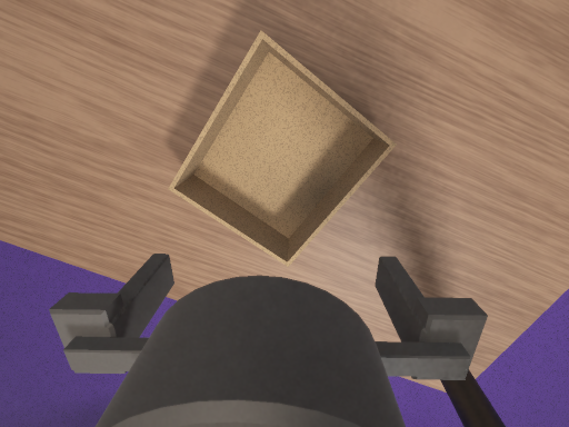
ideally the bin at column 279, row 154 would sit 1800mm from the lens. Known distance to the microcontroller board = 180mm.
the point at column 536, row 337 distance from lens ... 1308mm.
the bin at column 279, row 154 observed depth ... 358mm.
